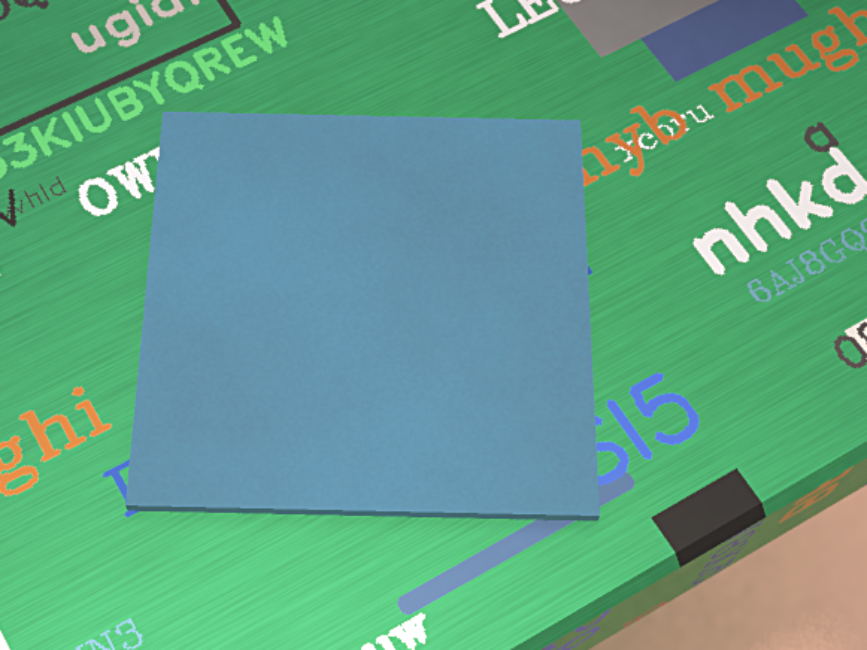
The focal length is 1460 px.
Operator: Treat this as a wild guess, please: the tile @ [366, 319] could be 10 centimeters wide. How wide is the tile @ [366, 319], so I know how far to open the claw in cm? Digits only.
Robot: 7
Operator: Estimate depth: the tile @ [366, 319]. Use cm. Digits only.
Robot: 24
